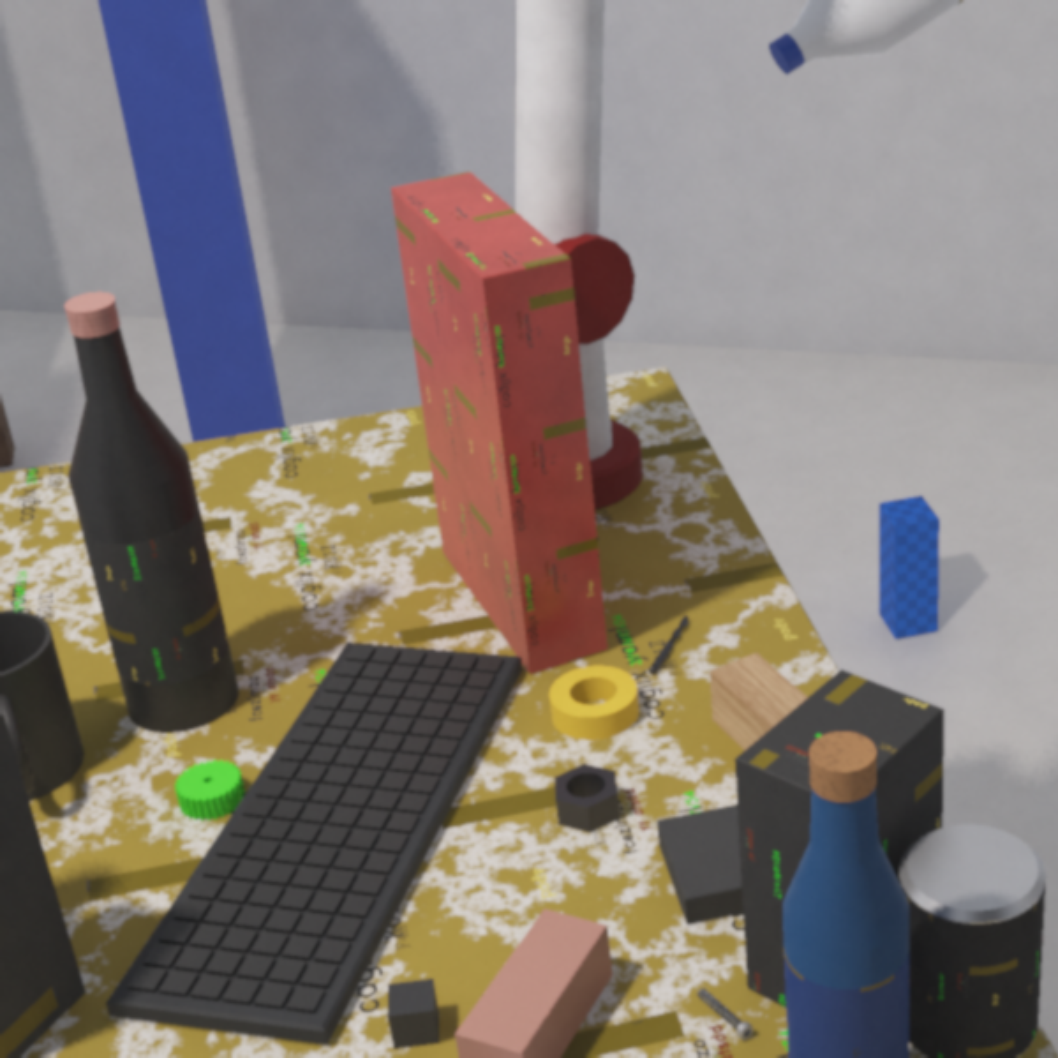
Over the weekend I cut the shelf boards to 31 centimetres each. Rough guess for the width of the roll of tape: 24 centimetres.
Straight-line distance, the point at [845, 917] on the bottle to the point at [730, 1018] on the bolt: 18 centimetres.
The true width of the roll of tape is 6 centimetres.
